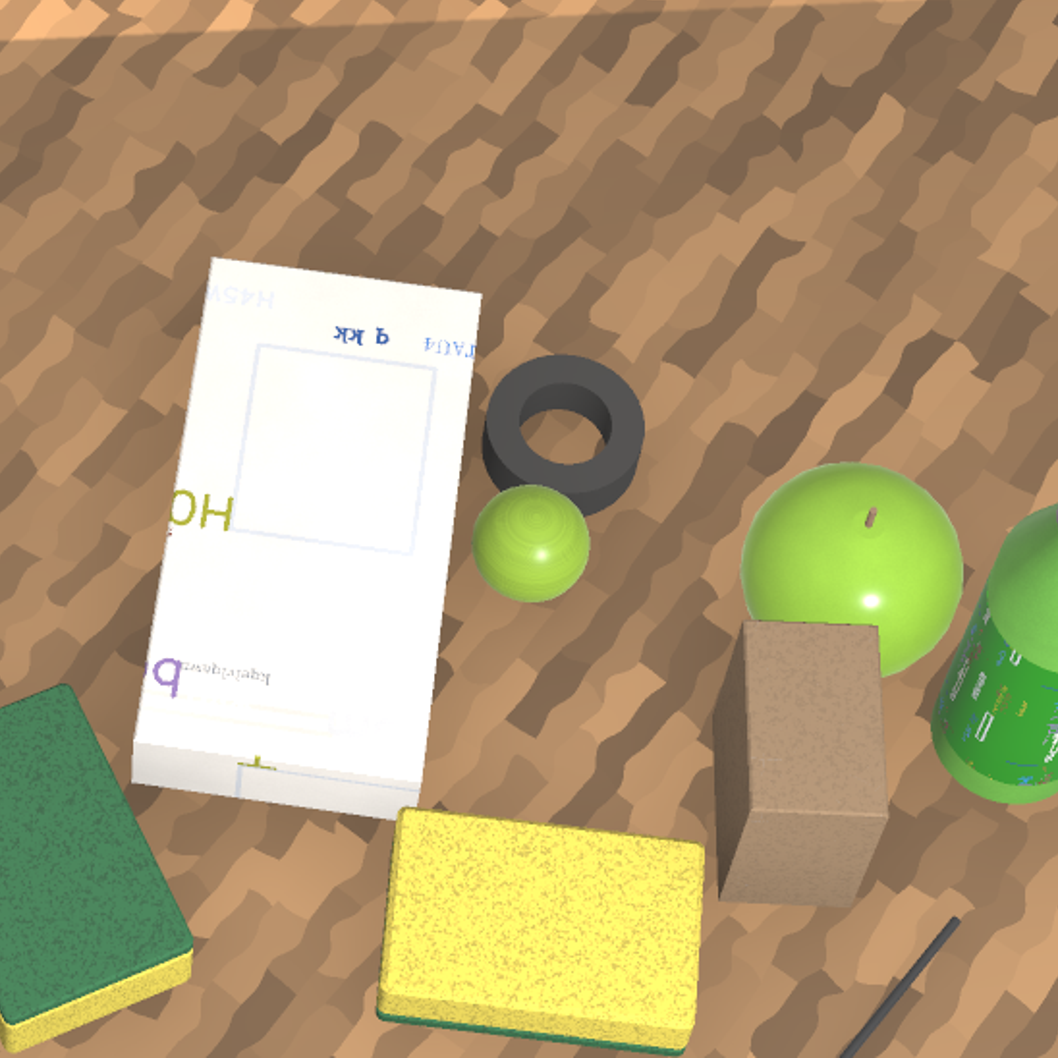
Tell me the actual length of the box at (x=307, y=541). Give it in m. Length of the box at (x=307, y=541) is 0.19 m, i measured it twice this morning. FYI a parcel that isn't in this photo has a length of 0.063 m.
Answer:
0.19 m
